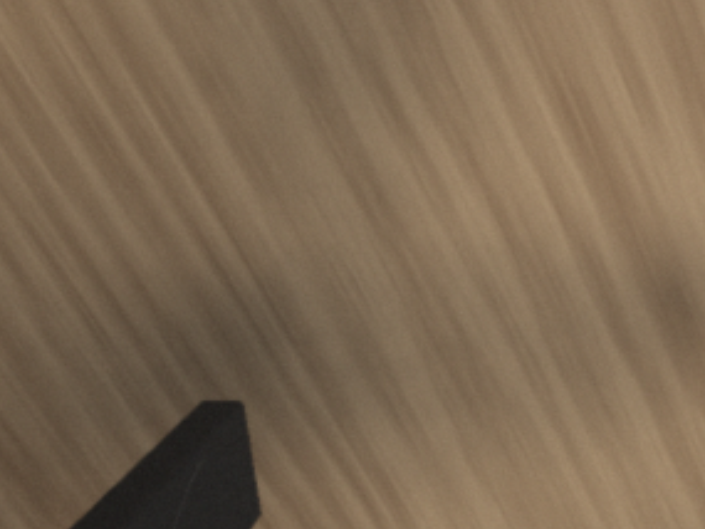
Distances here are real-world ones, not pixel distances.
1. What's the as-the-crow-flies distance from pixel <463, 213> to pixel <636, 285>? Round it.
2in
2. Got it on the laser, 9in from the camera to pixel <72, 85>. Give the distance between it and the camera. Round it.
9in
